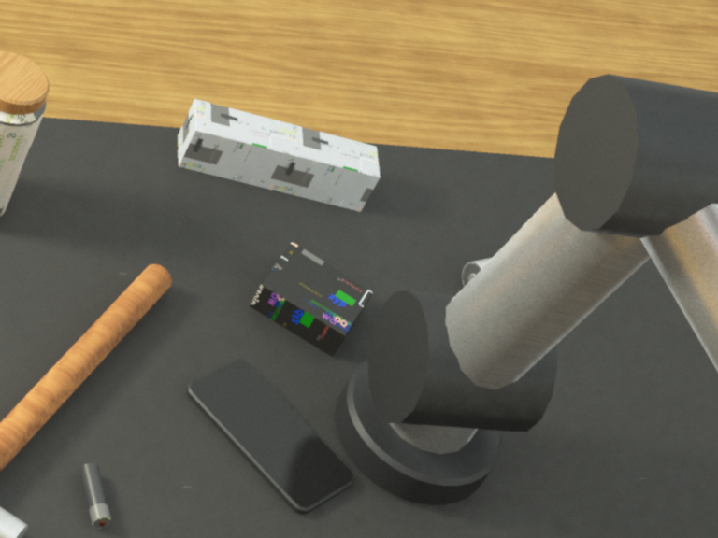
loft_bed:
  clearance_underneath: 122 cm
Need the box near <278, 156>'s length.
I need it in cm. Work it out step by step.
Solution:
Depth: about 184.8 cm
Edges: (180, 131), (377, 180)
Apparent size = sqrt((377 - 180)^2 + (180 - 131)^2) = 203 px
Focal length: about 2070 px
Real size = depth * apparent size / focal length = 184.8 * 203 / 2070 = 18.1 cm
